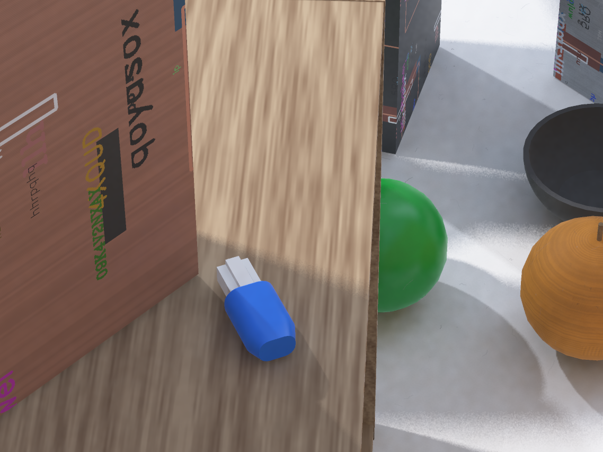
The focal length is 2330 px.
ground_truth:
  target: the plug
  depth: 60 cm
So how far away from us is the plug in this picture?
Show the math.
Distance from the camera ≈ 60.0 cm (your figure)
No estimate is needed, so the answer is 60.0 cm.
